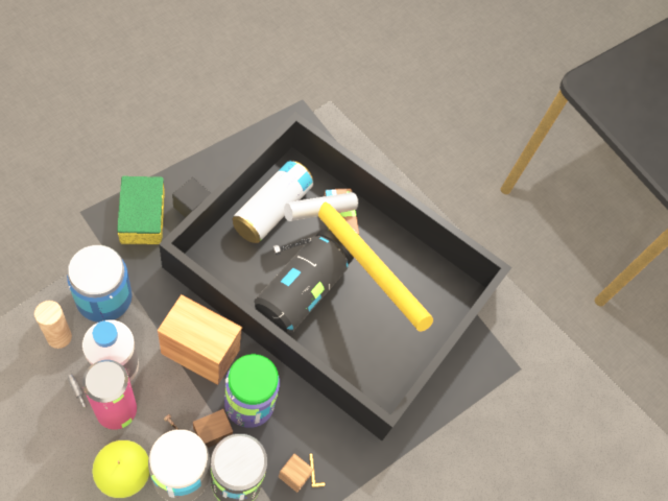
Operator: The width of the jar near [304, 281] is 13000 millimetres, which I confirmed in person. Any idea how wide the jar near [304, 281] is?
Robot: It looks closer to 67 millimetres, so I'd double-check that 13000 millimetres.
